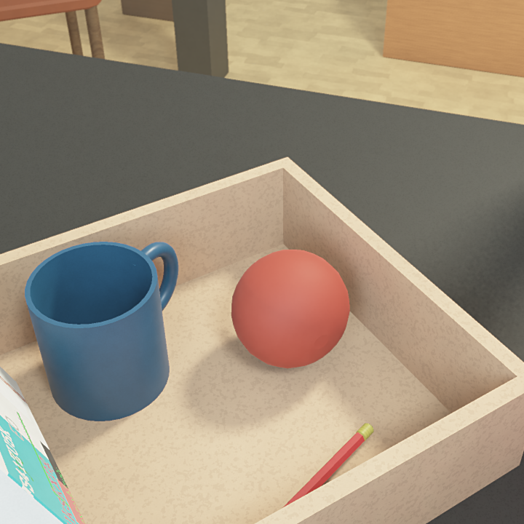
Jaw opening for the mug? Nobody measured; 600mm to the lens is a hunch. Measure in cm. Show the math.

Depth ≈ 47.7 cm
Edges: (34, 331), (164, 331)
Span in pixels = 164 - 34 = 130 px
Focal length ≈ 800 px
True span = depth × span in pixels / focal length = 47.7 × 130 / 800 = 7.8 cm
